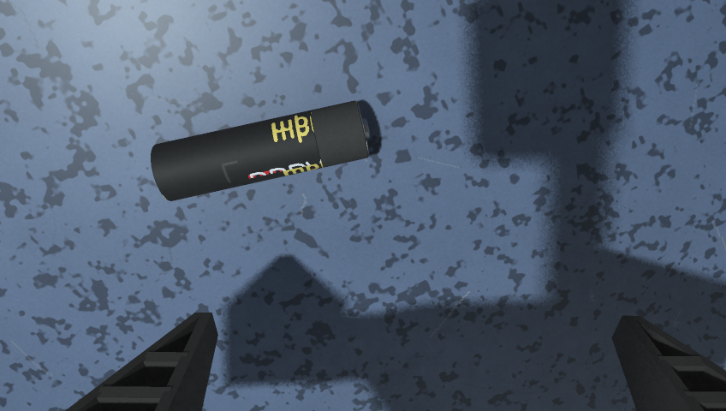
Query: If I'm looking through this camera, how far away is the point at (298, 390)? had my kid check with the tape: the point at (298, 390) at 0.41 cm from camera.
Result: That 0.41 cm doesn't fit this picture. I'd estimate 15.5 cm.
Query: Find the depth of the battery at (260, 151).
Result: 11.5 cm
